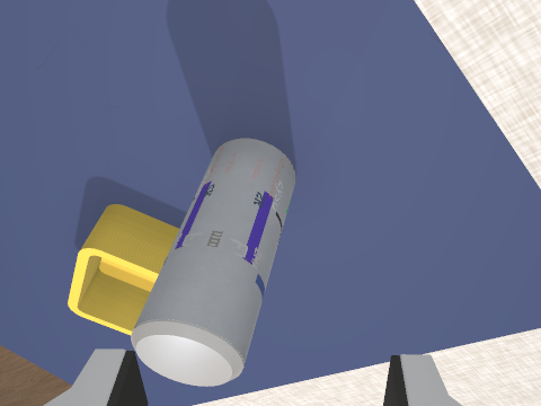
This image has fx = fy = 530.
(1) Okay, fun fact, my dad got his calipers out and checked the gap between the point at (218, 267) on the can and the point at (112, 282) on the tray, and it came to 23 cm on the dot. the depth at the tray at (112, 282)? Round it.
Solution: about 44 cm
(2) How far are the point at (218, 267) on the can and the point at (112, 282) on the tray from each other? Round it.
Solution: 23 cm
